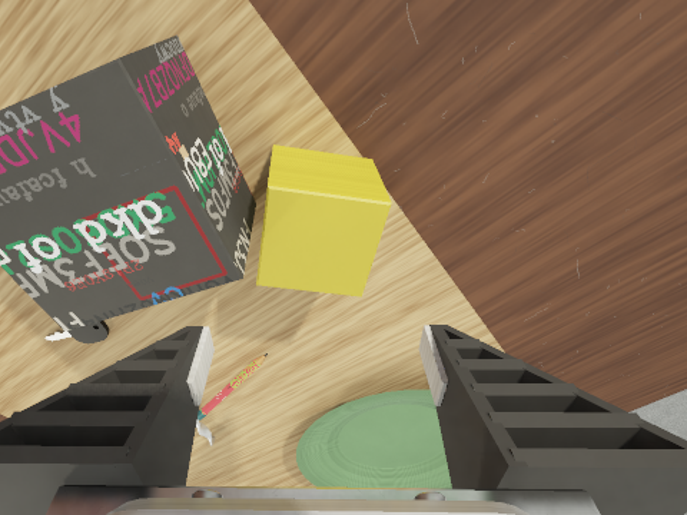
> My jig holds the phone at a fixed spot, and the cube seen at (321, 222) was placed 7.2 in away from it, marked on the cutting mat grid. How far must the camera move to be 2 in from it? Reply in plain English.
That comes to 5.2 in.
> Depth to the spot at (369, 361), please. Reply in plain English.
The range from the camera to the spot at (369, 361) is 12.9 in.
